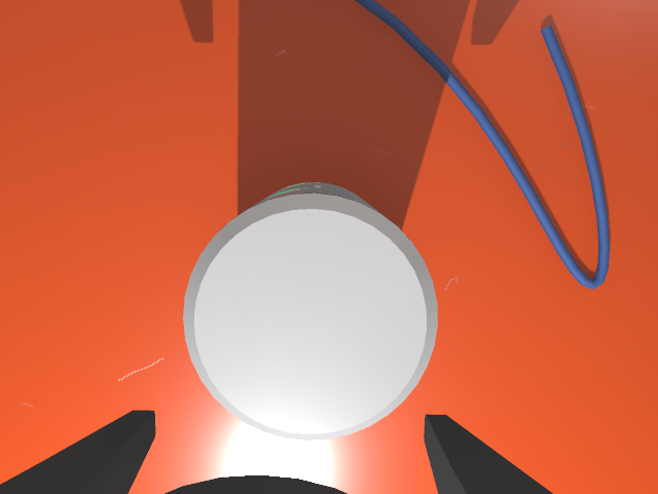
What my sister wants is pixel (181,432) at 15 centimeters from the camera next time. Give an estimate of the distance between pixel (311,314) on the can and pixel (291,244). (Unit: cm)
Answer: 2.1 centimeters.
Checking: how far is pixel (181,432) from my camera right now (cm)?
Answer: 27.4 centimeters.
